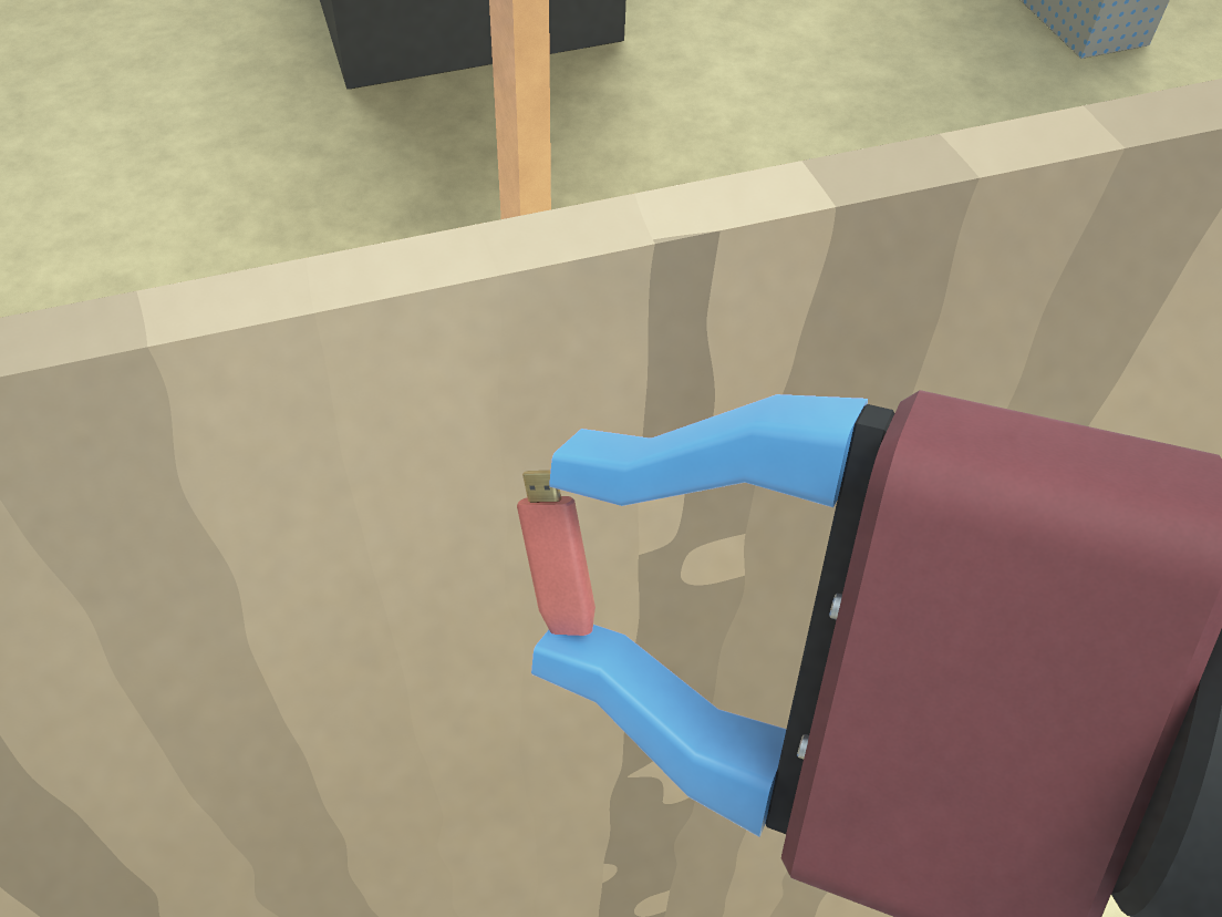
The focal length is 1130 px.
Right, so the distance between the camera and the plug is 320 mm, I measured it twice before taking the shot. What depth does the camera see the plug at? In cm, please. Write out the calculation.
Depth = 32.0 cm, as given
So the depth is 32.0 cm.
